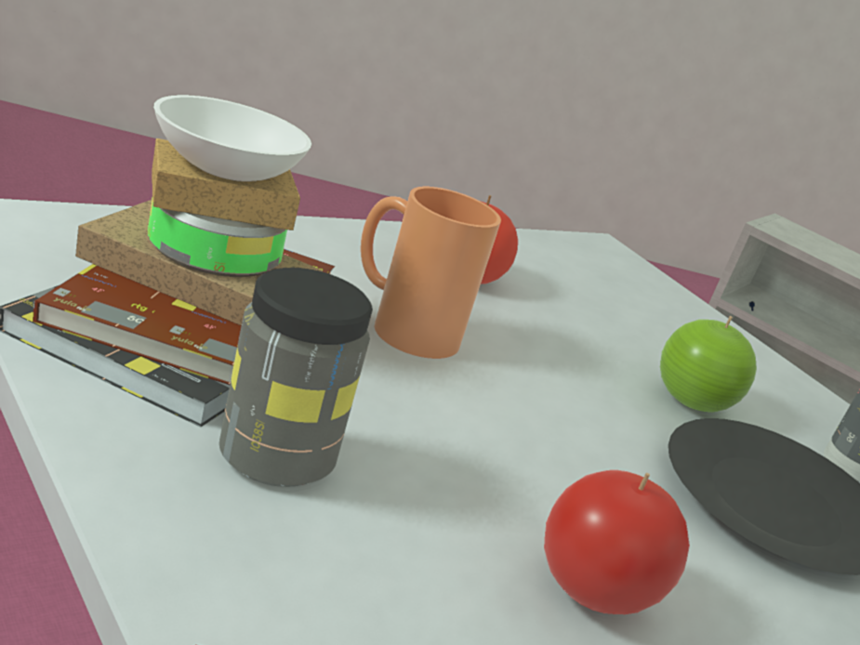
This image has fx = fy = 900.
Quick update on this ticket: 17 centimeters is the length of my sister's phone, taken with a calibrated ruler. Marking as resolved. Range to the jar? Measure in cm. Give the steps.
Real size ≈ 12.1 cm
Opposite edges: (275, 486), (318, 270)
Apparent size = √((318 − 275)² + (486 − 270)²) = 220 px
Depth = focal length × real size ÷ apparent size = 900 × 12.1 ÷ 220 = 49.5 cm
